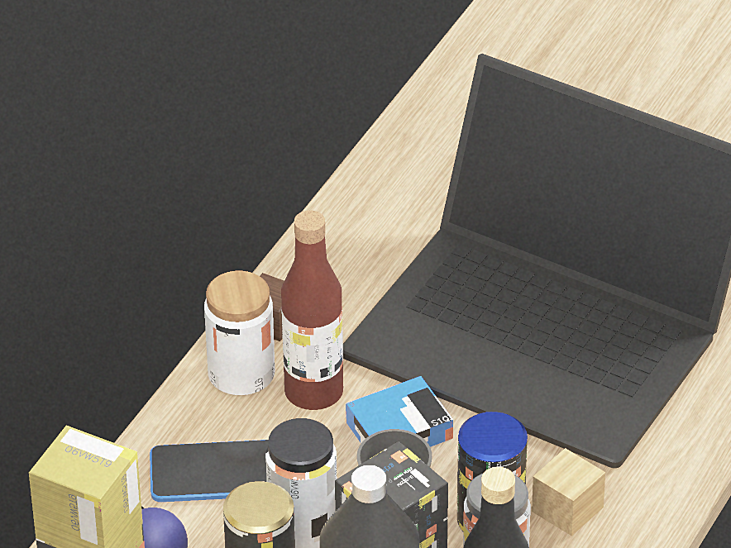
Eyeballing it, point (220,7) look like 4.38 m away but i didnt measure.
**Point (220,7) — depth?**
5.1 m

